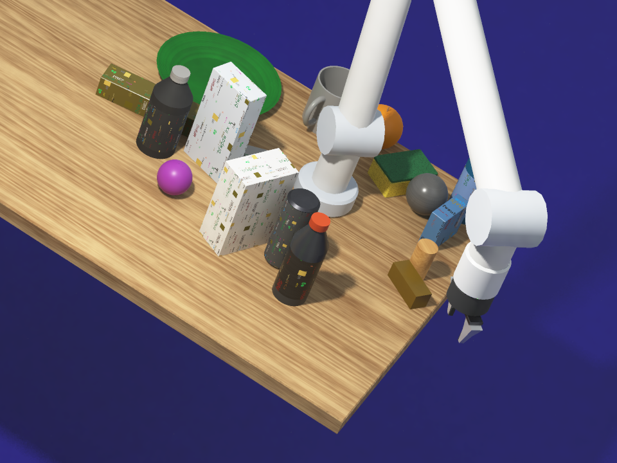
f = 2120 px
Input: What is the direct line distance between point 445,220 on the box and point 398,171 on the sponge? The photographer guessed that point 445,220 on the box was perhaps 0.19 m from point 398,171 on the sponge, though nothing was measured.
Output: 0.15 m
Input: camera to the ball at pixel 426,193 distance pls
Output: 3.47 m
